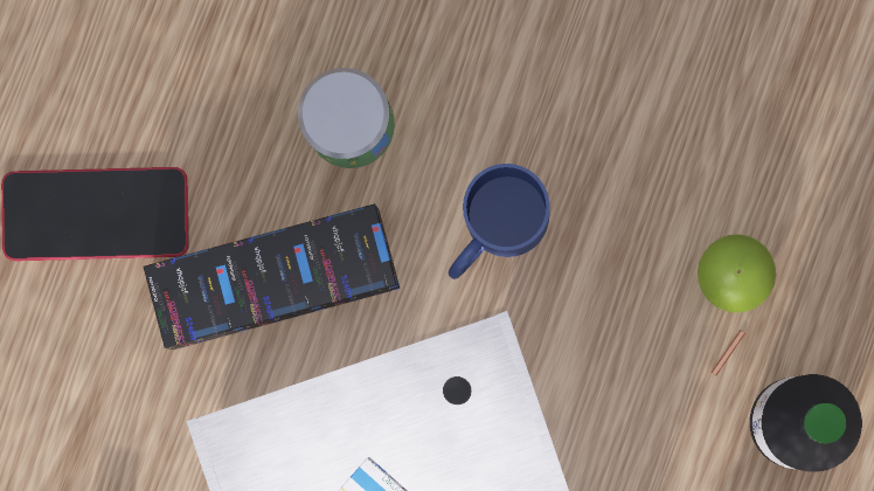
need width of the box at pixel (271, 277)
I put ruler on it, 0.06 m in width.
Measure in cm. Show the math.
Physical span: about 6.0 cm (from the question)
No estimate is needed, so the answer is 6.0 cm.
